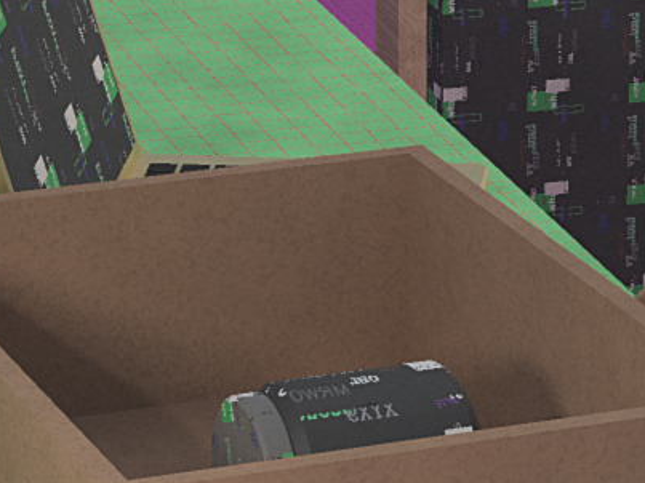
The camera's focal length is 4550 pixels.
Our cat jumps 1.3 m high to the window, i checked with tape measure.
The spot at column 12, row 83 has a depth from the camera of 2.4 m.
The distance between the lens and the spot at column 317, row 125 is 2.75 m.
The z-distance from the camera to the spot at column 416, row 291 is 2.3 m.
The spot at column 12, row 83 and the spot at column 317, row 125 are 0.38 m apart.
